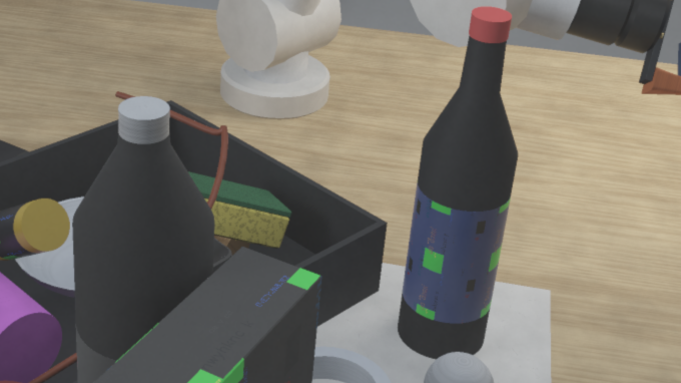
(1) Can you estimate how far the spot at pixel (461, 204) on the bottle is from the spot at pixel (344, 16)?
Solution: 2.789 metres.
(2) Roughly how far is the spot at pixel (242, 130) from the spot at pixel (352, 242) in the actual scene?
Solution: 0.35 metres.
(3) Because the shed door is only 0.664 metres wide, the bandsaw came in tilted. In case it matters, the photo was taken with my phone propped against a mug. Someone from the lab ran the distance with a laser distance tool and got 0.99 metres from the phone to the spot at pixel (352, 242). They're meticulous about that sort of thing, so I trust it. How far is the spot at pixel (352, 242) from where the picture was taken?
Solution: 0.99 metres.
